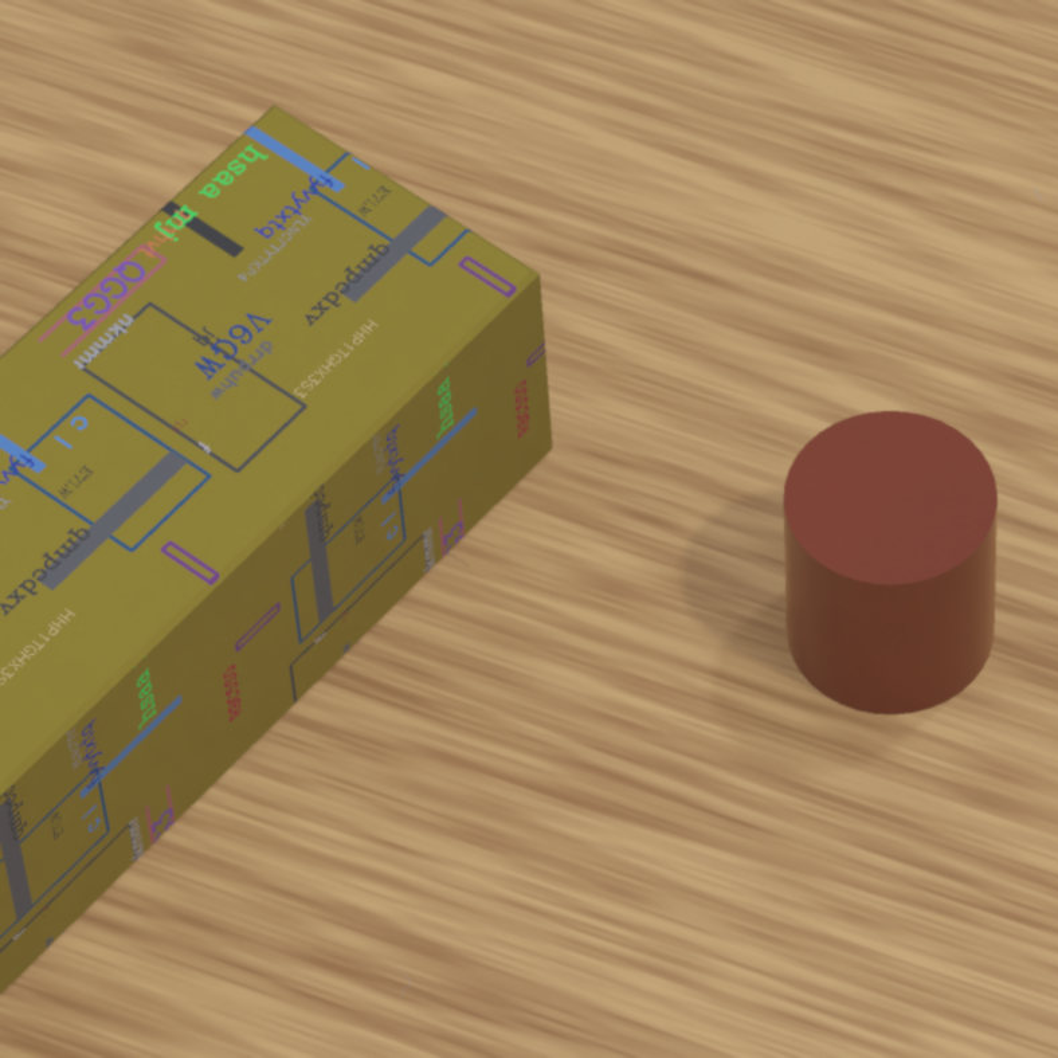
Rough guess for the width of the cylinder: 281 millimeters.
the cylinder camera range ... 782 millimeters
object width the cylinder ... 26 millimeters
